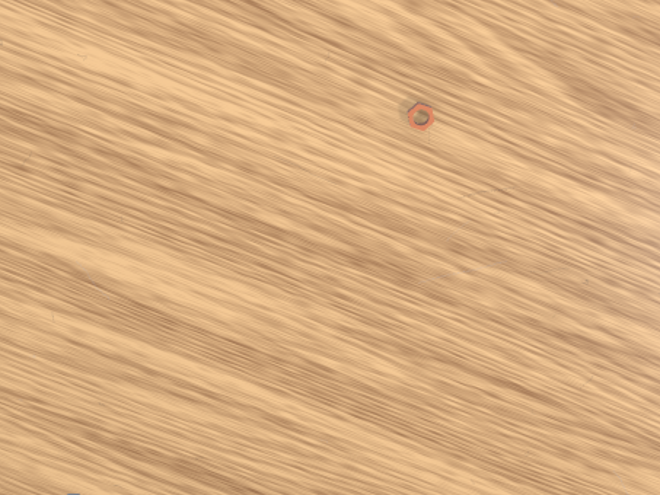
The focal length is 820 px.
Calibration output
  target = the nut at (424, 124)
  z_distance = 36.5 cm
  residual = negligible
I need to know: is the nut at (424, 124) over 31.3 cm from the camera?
yes
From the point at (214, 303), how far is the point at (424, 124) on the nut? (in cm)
13.5 cm
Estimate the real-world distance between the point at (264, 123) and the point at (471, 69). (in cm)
9.6 cm
